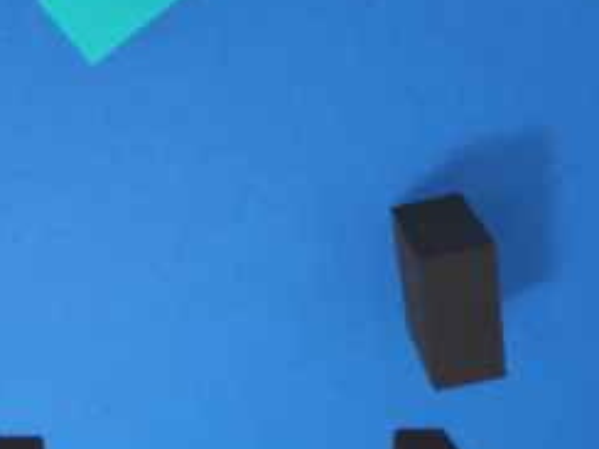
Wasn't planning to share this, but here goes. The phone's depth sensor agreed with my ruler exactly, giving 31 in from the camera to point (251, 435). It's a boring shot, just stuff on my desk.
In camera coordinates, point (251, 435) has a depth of 31 in.
